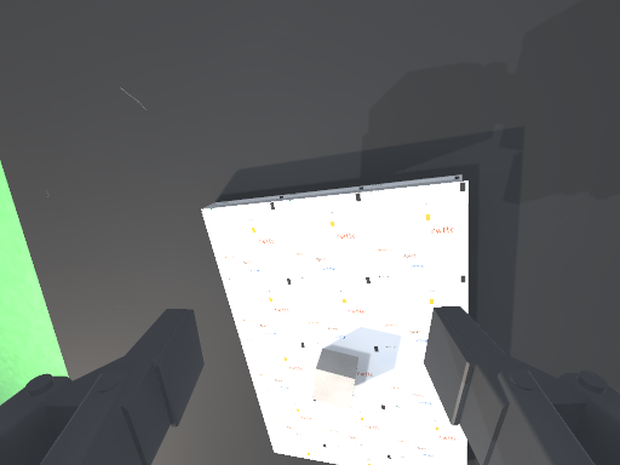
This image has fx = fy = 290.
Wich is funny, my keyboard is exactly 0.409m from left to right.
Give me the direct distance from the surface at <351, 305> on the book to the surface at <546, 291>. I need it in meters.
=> 0.116m.
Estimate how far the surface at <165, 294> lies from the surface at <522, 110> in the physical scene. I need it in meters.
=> 0.291m.
